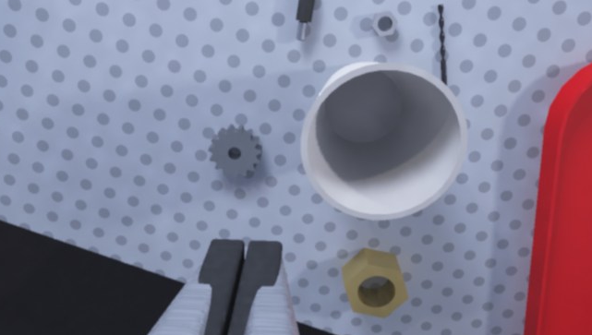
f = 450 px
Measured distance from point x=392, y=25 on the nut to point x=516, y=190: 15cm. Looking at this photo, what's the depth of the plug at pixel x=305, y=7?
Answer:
Around 26.6cm
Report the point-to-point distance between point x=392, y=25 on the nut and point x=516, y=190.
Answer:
15cm
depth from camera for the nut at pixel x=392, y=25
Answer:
Around 27.2cm
